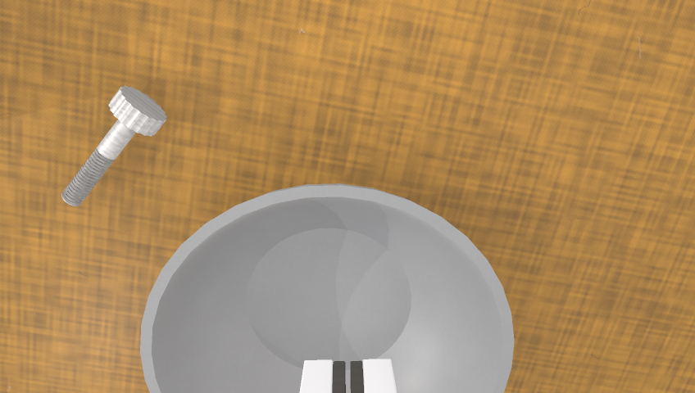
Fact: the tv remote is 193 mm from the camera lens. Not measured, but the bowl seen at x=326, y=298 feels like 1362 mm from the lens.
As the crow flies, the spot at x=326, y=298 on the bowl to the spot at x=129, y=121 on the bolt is 80 mm.
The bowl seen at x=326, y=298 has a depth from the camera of 186 mm.
